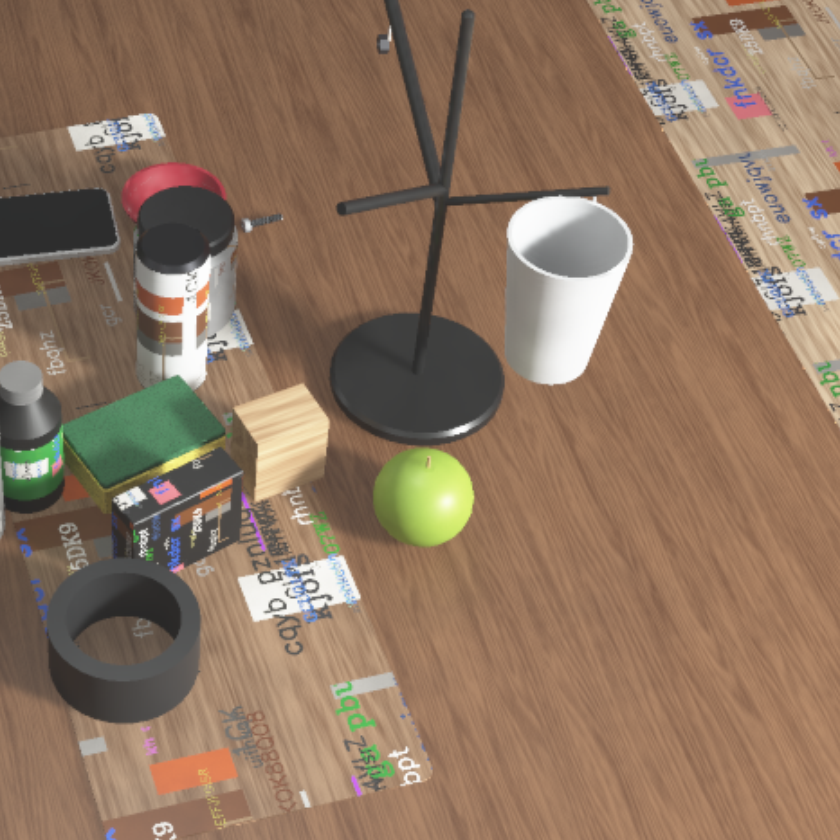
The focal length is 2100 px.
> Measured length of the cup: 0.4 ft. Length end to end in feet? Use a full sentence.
The true length of the cup, not its pixel size, is 0.4 ft.
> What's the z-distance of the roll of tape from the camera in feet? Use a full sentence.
Along the camera's viewing axis, the roll of tape is 4.6 ft out.
